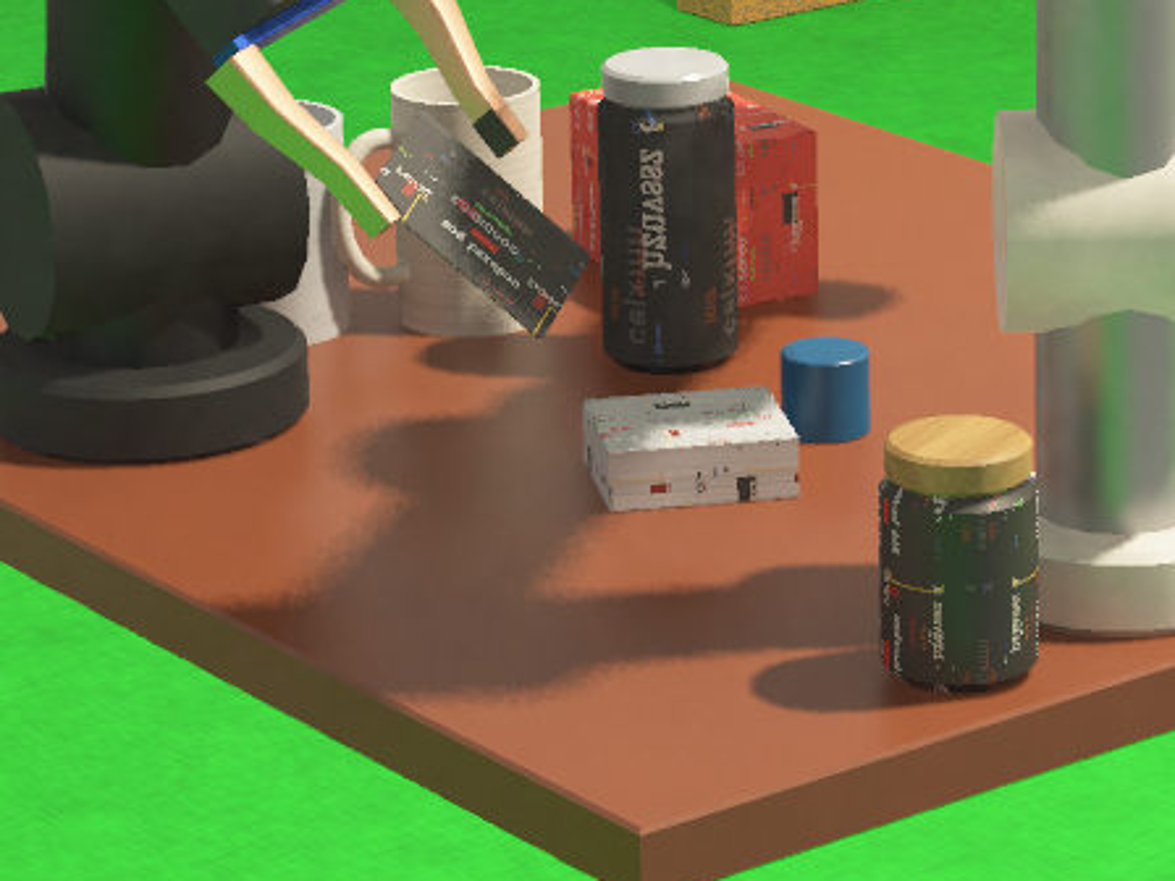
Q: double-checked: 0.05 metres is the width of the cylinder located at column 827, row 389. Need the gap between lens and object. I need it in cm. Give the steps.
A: Physical size ≈ 5.0 cm (as stated)
Opposite edges: (782, 390), (869, 390)
Apparent size = 869 − 782 = 87 px
Focal length ≈ 5170 px
Depth = focal length × physical size / apparent size = 5170 × 5.0 / 87 = 297.1 cm
